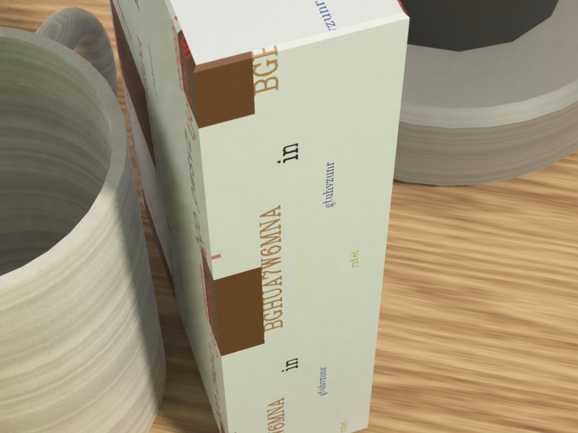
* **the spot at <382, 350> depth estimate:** 350 millimetres
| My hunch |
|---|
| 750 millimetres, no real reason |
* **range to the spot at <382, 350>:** 350 millimetres
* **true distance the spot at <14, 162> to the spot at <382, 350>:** 113 millimetres
